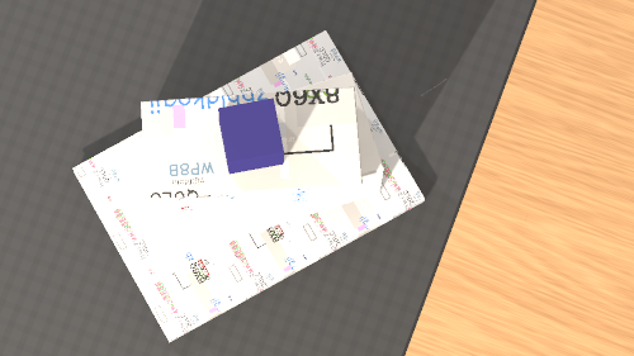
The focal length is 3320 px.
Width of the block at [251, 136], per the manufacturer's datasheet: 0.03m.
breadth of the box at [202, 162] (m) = 0.06
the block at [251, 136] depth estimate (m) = 1.74
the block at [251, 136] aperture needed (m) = 0.03
